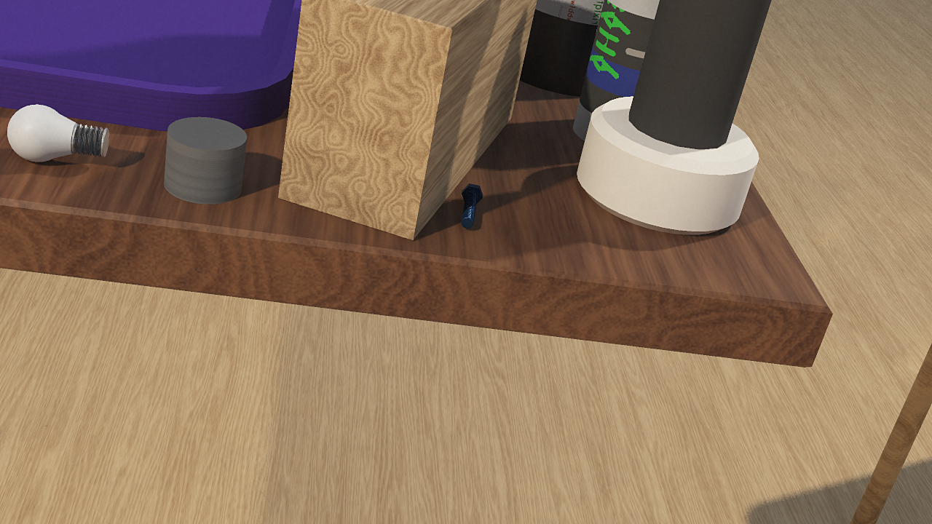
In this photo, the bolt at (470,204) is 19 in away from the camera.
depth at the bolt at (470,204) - 19 in.
